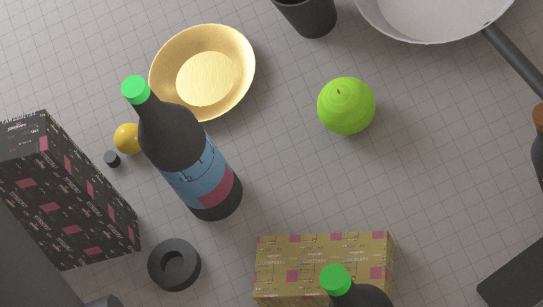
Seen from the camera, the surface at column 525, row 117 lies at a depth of 2 meters.
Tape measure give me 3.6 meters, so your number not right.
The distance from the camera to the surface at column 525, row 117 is 3.6 meters.
